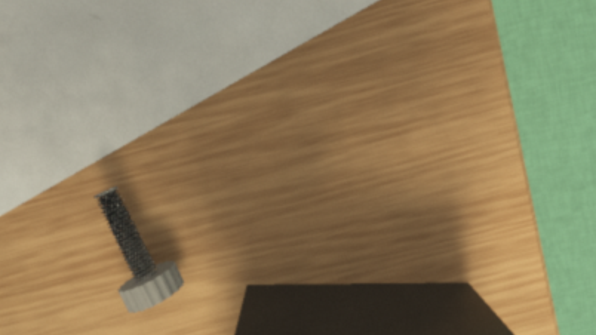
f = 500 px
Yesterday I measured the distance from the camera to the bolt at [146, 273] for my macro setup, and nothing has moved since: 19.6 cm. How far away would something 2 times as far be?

That comes to 39.2 cm.

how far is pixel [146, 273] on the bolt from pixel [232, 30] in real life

I get 10 cm.

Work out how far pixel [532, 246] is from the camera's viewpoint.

The camera is 21.1 cm from pixel [532, 246].

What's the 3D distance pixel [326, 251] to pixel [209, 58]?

Straight line: 9.2 cm.

